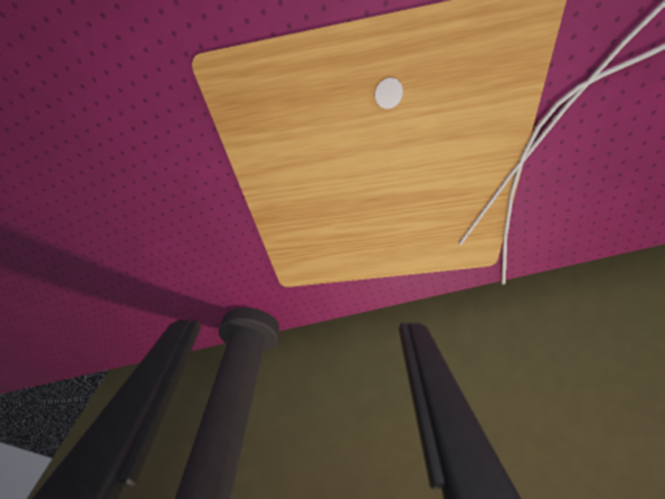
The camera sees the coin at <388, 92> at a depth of 239 millimeters.
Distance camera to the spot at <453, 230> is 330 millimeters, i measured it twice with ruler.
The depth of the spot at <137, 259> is 372 millimeters.
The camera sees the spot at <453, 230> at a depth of 330 millimeters.
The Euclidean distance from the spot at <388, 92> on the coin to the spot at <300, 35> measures 81 millimeters.
